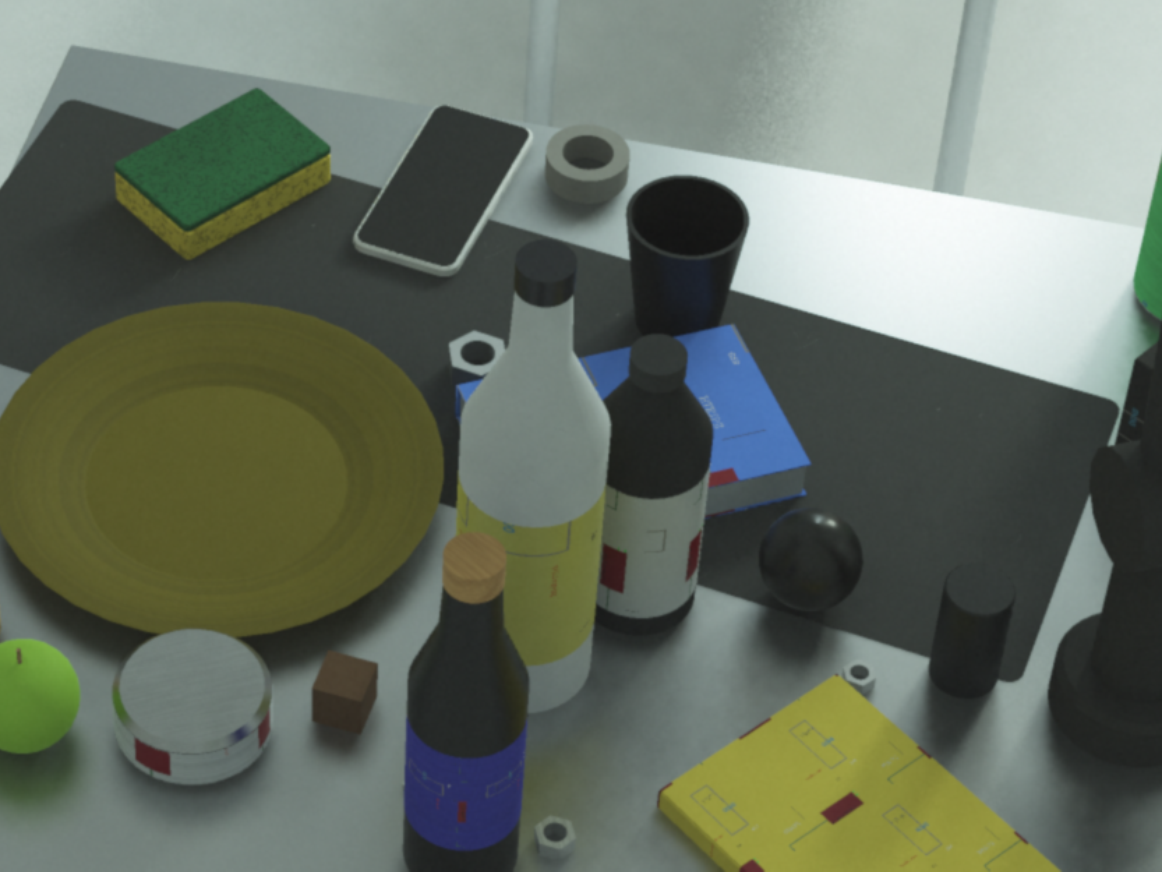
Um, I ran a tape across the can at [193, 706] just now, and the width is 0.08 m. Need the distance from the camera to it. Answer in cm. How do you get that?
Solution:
True span = 8.0 cm (as stated)
Opposite edges: (113, 706), (272, 706)
Span in the image = 272 - 113 = 159 px
Focal length ~ 3480 px
Depth = focal length * true span / span in the image = 3480 * 8.0 / 159 = 175.1 cm
